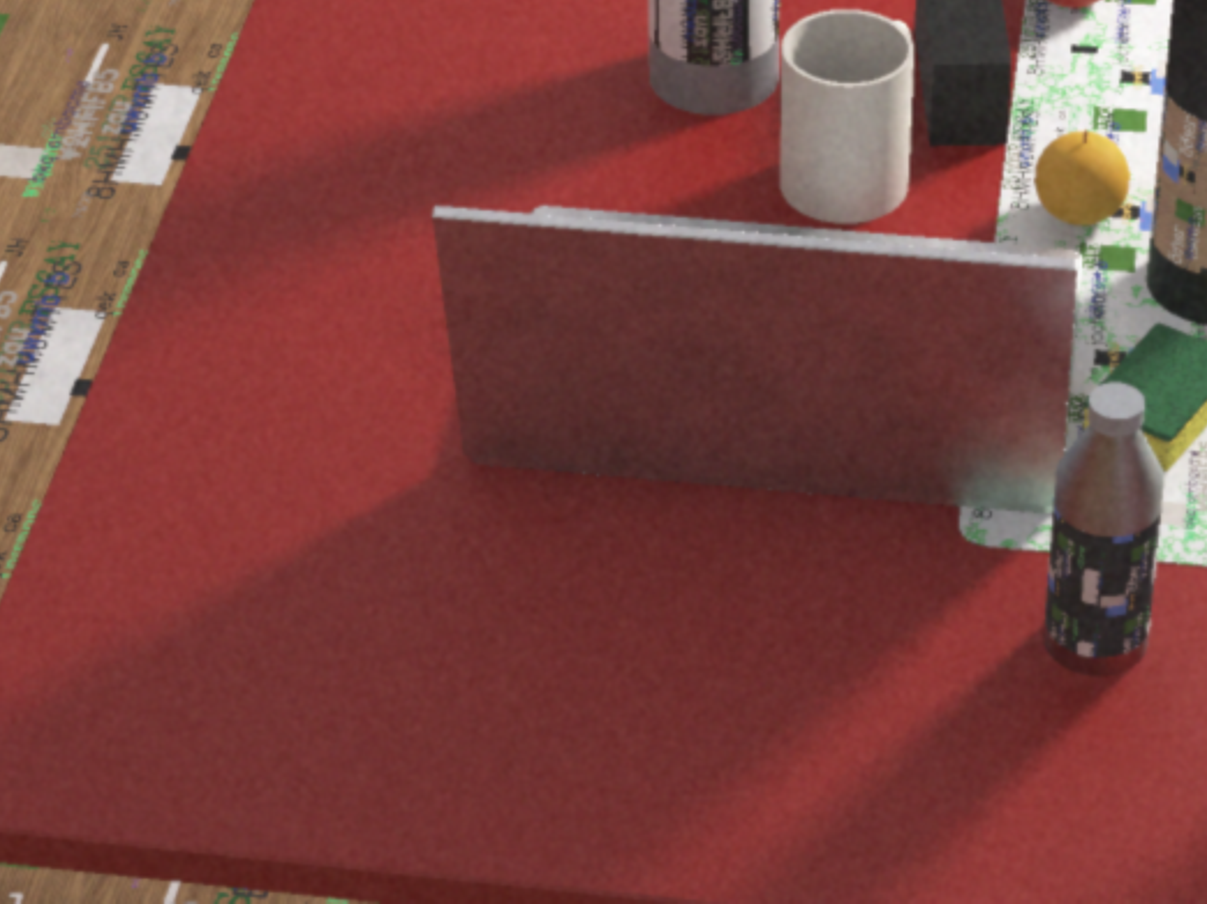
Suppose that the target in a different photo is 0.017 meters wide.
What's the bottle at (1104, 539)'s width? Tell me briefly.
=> I'd put it at 0.06 meters.
